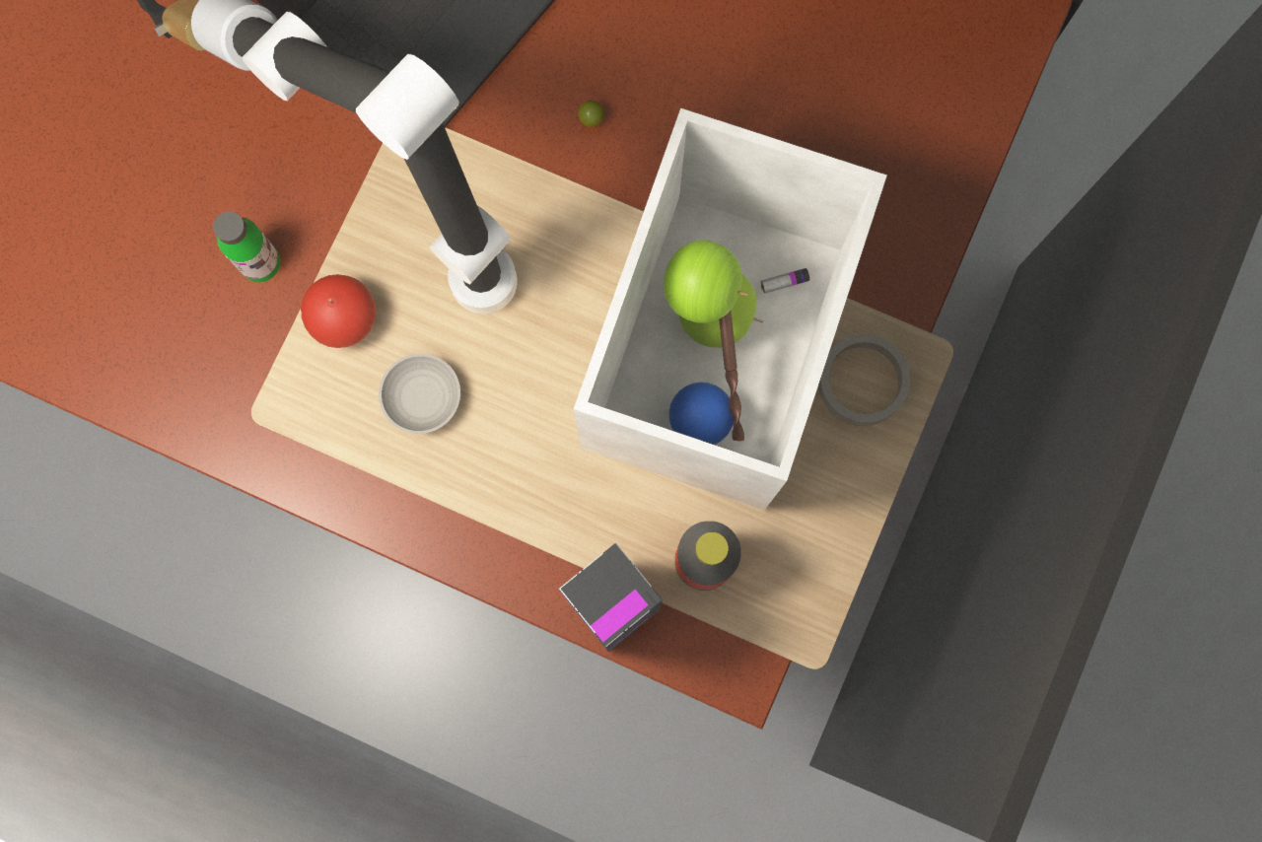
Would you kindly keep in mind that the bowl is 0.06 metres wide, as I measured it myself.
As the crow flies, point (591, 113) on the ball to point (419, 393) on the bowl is 0.25 metres.
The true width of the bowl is 0.06 metres.
